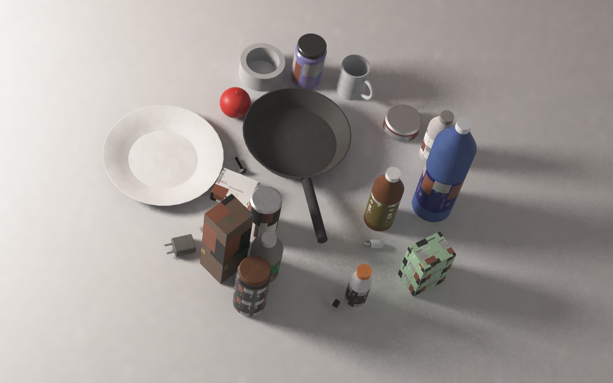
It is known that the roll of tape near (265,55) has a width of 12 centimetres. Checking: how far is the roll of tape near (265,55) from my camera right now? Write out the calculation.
Physical size = 12.0 cm (as stated)
Opposite edges: (239, 63), (283, 71)
Size in pixels = sqrt((283 - 239)^2 + (71 - 63)^2) = 45 px
Focal length ≈ 1200 px
Depth = focal length * physical size / size in pixels = 1200 * 12.0 / 45 = 320.0 cm
